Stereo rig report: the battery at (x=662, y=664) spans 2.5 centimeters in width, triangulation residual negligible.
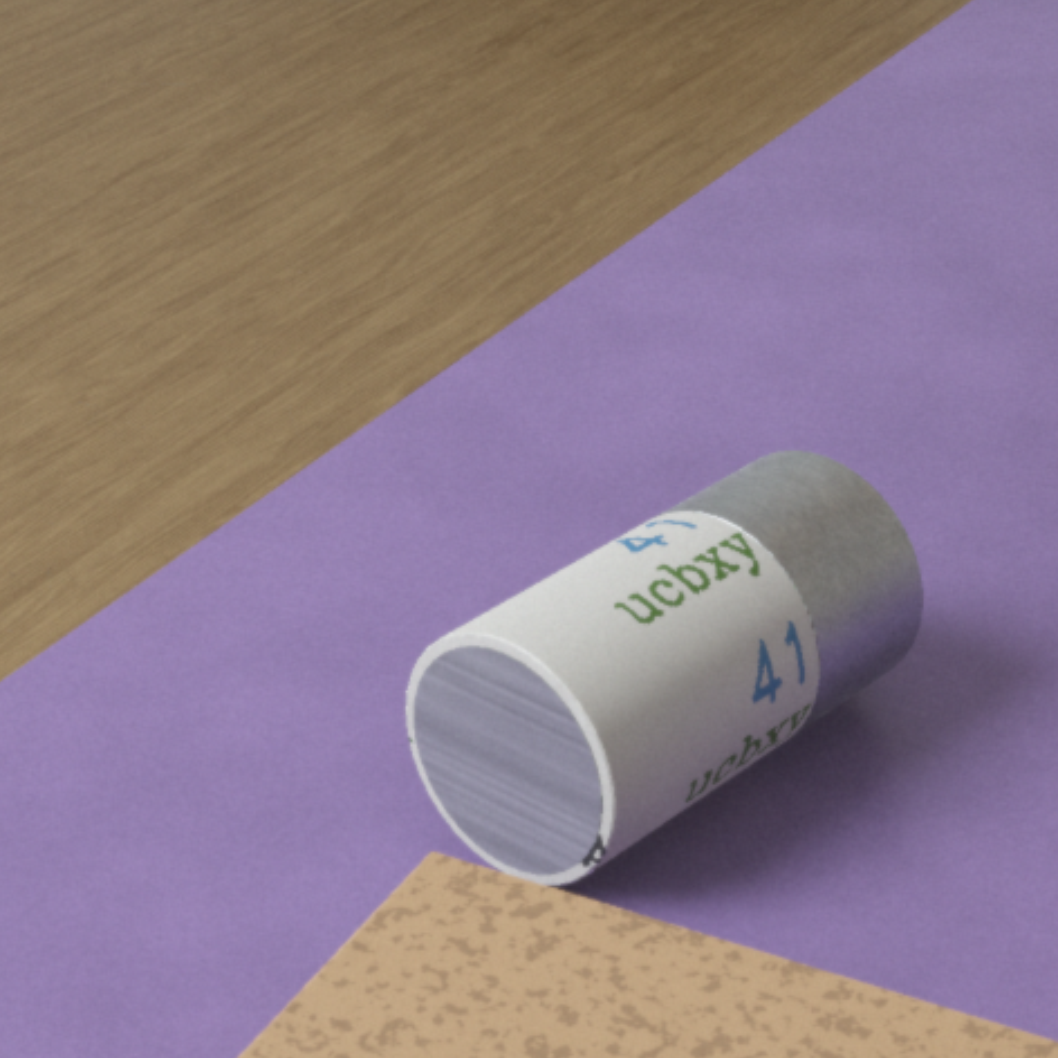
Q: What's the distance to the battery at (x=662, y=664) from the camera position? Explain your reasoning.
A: True span = 2.5 cm (as stated)
Opposite edges: (594, 552), (739, 771)
Apparent span = √((739 - 594)² + (771 - 552)²) = 263 px
Focal length ≈ 2870 px
Depth = focal length × true span / apparent span = 2870 × 2.5 / 263 = 27.3 cm
